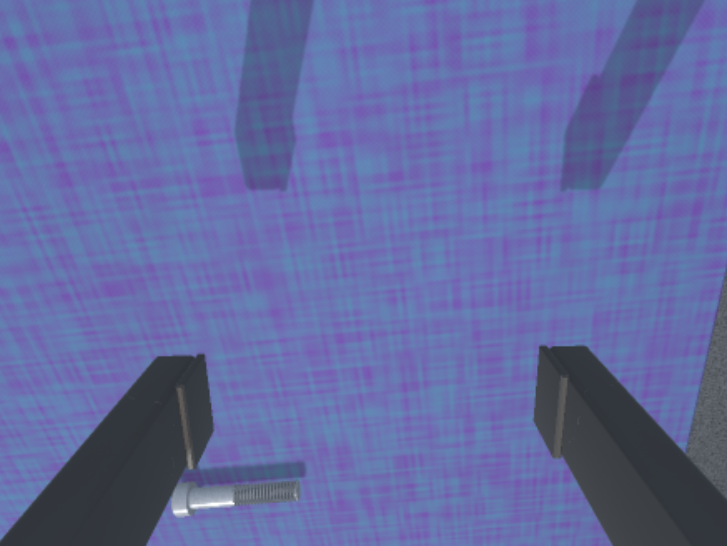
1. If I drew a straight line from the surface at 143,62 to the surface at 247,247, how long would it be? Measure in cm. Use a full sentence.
A straight line from the surface at 143,62 to the surface at 247,247 would be 5.8 centimeters long.
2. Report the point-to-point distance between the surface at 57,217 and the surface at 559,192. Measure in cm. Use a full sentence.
The 3D distance between the surface at 57,217 and the surface at 559,192 comes to 15.1 centimeters.
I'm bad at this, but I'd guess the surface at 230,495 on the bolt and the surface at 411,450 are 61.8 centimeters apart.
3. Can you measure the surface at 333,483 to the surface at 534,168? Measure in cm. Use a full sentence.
The 3D distance between the surface at 333,483 and the surface at 534,168 comes to 14.6 centimeters.
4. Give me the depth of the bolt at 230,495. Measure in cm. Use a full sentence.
The camera sees the bolt at 230,495 at a depth of 20.6 centimeters.
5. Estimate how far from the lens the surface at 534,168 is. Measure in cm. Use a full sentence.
The range from the camera to the surface at 534,168 is 15.1 centimeters.
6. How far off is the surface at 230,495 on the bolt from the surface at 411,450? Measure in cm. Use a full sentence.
The vector from the surface at 230,495 on the bolt to the surface at 411,450 has a length of 7.2 centimeters.
